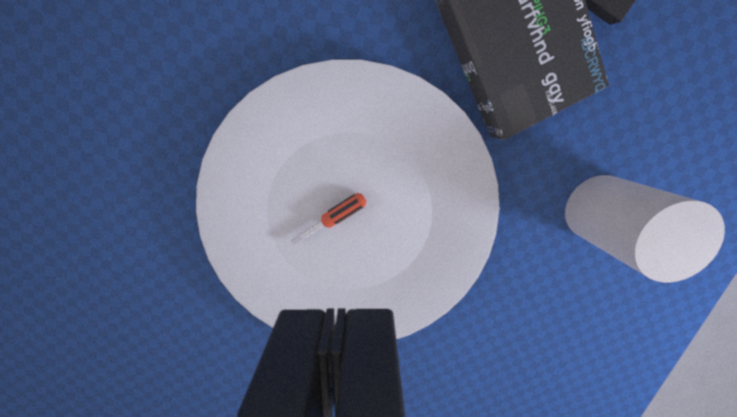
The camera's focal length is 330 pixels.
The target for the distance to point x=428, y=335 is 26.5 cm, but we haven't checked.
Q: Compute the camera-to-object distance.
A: 35.7 cm.
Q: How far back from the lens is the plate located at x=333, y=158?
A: 29.3 cm.
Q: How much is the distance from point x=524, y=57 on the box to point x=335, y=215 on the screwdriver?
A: 19.3 cm.
